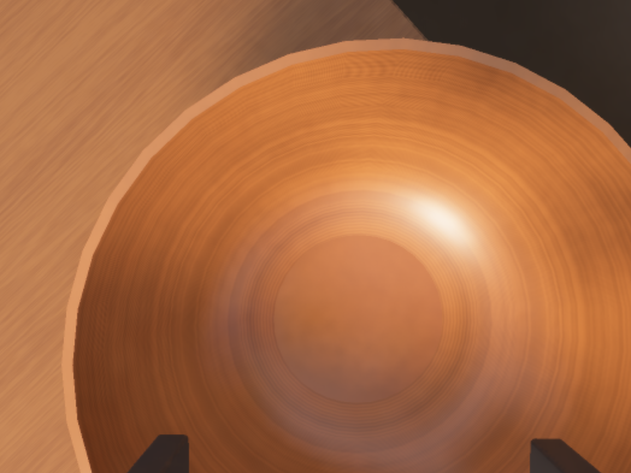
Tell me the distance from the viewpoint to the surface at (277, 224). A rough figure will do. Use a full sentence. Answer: In camera coordinates, the surface at (277, 224) has a depth of 19 cm.
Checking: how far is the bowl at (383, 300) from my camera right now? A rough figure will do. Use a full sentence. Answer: The depth of the bowl at (383, 300) is 20 cm.
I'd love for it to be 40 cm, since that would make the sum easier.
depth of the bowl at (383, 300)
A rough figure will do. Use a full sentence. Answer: In camera coordinates, the bowl at (383, 300) has a depth of 20 cm.
